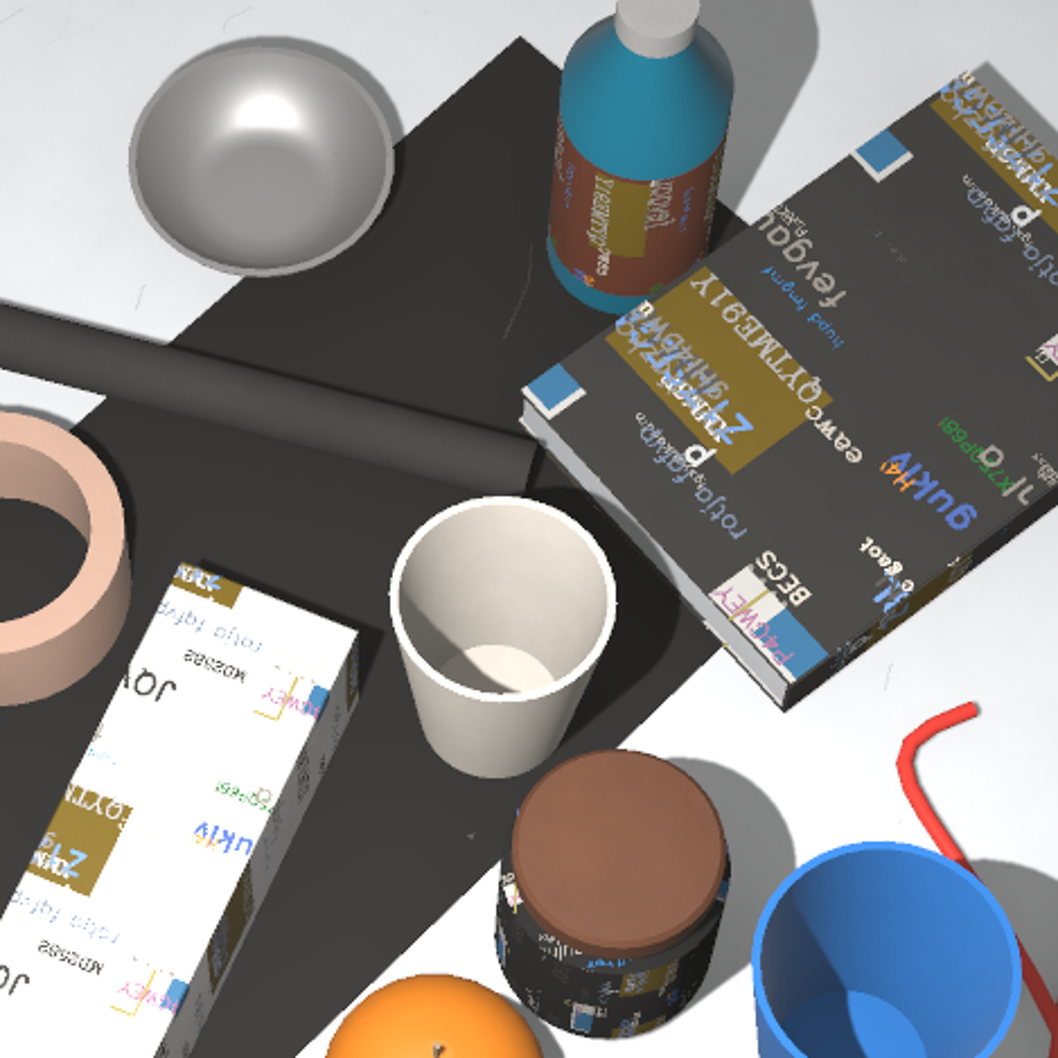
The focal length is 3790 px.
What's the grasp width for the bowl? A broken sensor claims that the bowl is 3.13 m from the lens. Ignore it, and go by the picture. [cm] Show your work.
Distance ≈ 150.8 cm
Edge pixels: (129, 162), (393, 162)
Span in pixels = 393 − 129 = 264 px
True span = distance × span in pixels / focal length = 150.8 × 264 / 3790 = 10.5 cm
